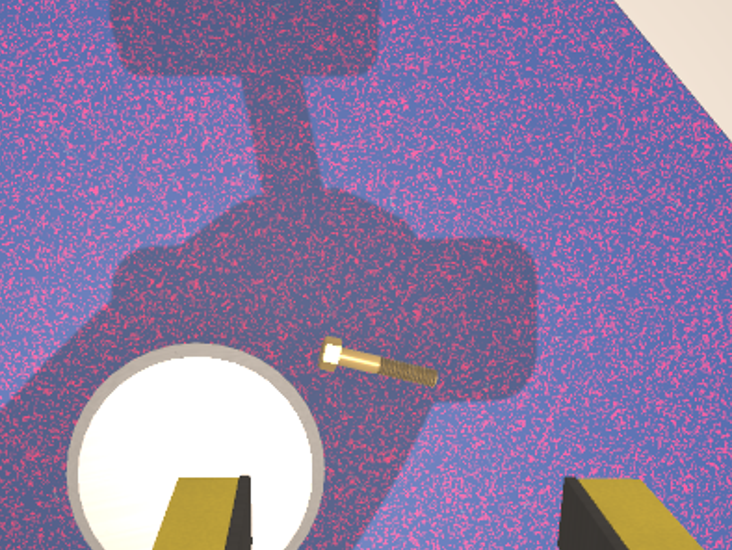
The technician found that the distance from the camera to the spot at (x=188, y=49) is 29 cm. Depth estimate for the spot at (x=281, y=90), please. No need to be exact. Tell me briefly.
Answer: The camera is separated from the spot at (x=281, y=90) by 29 cm.
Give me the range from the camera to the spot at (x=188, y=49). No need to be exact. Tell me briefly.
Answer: The spot at (x=188, y=49) has a depth from the camera of 29 cm.
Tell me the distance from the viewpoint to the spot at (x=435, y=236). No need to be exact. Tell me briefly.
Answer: The range from the camera to the spot at (x=435, y=236) is 30 cm.
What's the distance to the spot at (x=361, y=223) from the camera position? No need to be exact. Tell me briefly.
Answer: The spot at (x=361, y=223) is at a depth of 30 cm.
